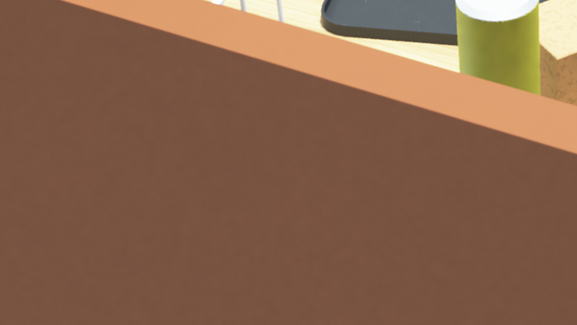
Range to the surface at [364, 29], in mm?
1318 millimeters.
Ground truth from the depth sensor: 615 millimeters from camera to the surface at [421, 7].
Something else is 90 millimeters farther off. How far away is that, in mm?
705 millimeters.
